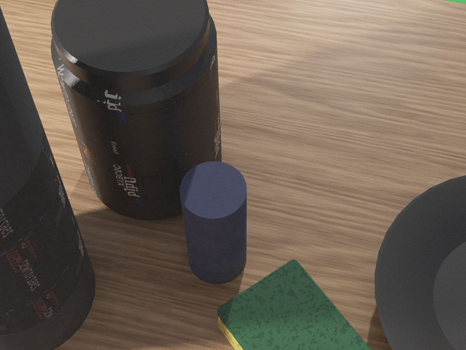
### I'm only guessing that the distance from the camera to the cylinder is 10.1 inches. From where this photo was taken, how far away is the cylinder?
16.9 inches

